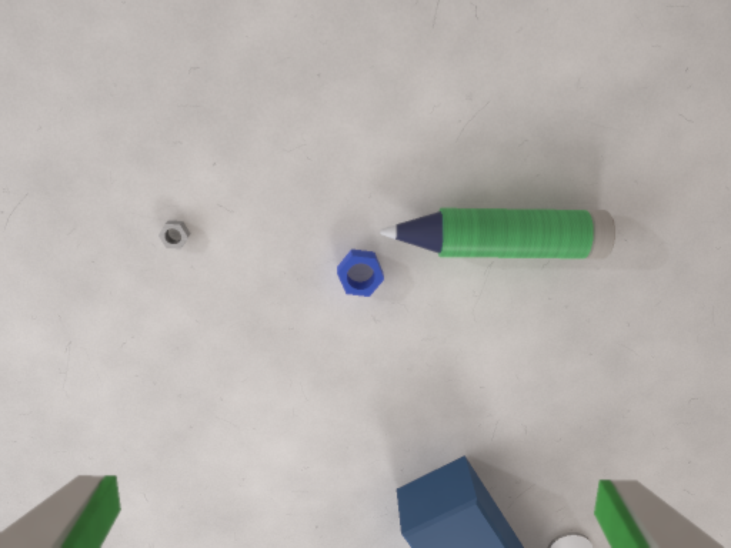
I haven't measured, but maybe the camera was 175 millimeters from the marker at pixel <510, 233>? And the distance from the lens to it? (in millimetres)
227 millimeters.
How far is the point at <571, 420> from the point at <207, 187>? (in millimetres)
185 millimeters.
